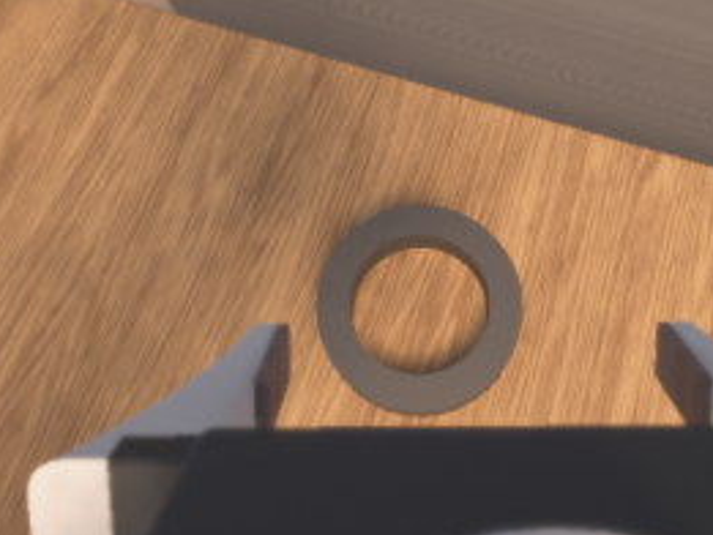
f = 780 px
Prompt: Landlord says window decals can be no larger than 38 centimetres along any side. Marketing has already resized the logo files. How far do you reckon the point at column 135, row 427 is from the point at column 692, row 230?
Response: 41.2 centimetres.

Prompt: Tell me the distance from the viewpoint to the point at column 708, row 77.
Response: 58.8 centimetres.

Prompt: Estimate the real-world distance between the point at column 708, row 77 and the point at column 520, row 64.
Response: 16.2 centimetres.

